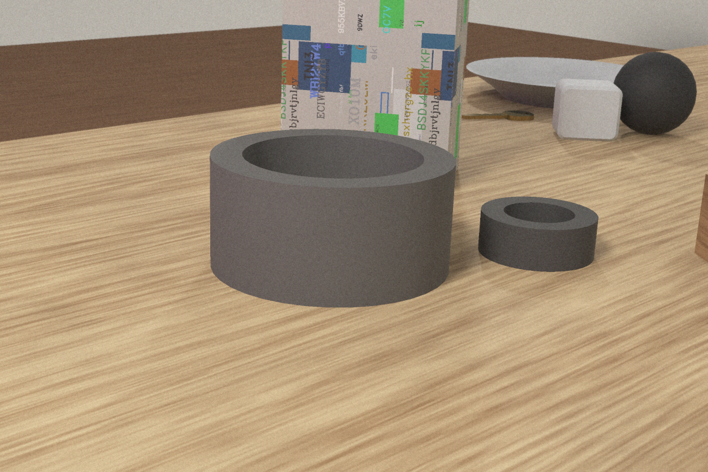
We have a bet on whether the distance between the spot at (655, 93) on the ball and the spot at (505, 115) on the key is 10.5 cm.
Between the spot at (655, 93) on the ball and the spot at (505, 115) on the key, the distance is 11.3 cm.
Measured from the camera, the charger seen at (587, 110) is 70.3 cm away.
